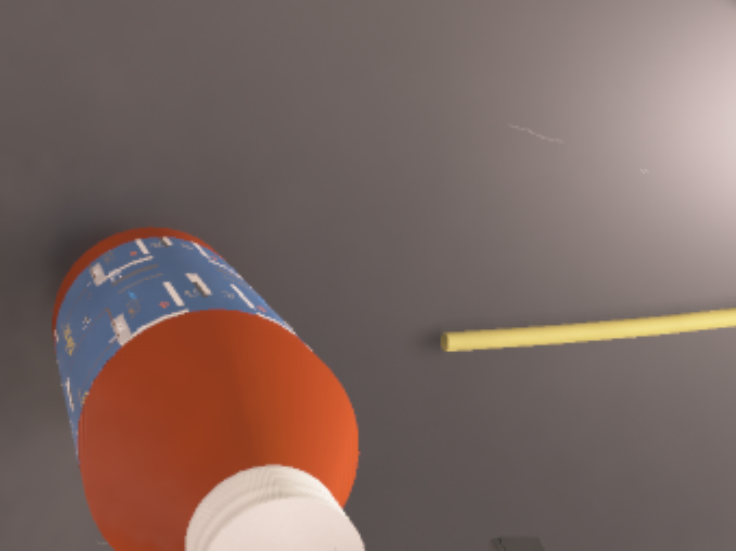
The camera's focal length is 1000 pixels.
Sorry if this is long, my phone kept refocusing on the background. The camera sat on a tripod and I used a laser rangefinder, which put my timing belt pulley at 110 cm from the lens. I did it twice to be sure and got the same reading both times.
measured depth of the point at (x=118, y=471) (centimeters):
19.6
